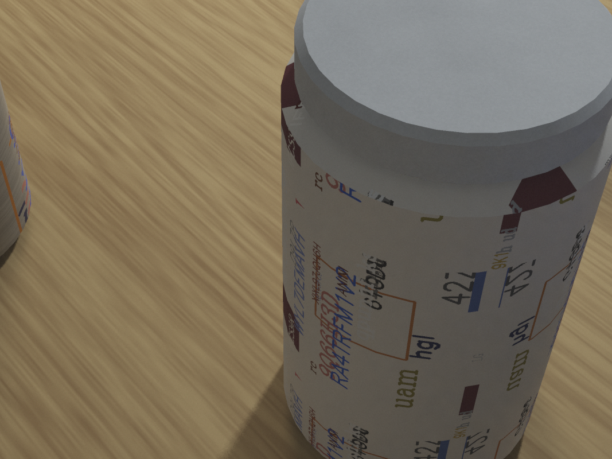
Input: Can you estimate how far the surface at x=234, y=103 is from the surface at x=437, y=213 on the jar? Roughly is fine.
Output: Around 24 centimetres, point to point.
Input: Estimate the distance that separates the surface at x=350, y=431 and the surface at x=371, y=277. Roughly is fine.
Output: The distance is about 7 centimetres.
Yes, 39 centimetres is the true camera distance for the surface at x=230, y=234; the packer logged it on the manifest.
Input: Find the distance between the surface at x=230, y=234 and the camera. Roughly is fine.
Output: The stated value is 39 centimetres.
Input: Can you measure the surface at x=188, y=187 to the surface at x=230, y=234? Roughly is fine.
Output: It comes to 3 centimetres.
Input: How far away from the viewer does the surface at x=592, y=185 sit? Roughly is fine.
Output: 23 centimetres.
